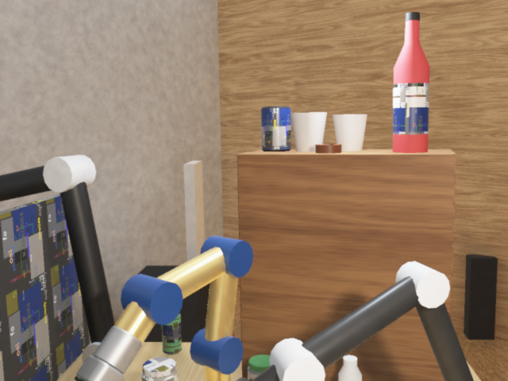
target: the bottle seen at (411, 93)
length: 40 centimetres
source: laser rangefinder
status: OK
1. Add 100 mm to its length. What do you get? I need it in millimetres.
That would be 500 mm.
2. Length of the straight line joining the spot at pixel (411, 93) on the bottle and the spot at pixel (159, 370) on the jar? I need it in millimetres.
I get 1038 mm.
